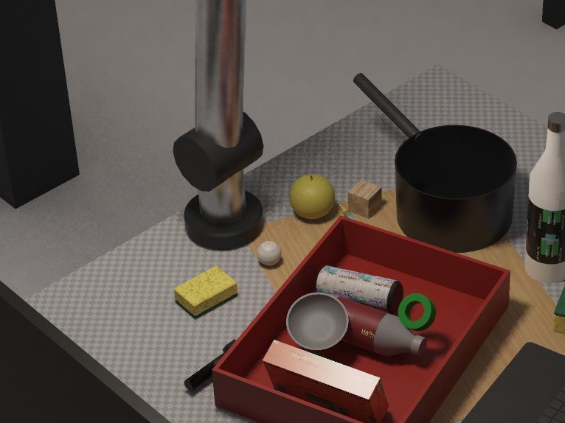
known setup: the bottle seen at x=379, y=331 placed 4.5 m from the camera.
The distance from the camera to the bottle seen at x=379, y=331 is 4.5 m.
